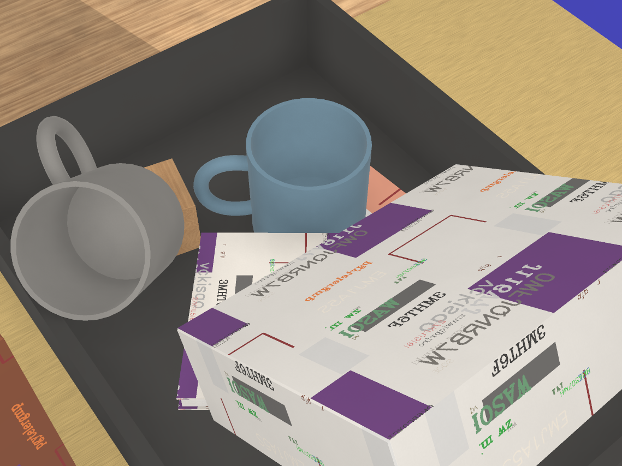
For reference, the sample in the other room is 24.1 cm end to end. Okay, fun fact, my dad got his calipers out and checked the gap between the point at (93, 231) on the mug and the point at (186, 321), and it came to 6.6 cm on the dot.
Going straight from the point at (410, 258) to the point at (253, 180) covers 12.7 cm.
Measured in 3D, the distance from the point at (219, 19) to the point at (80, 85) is 24.5 cm.
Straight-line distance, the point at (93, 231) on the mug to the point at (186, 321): 6.6 cm.
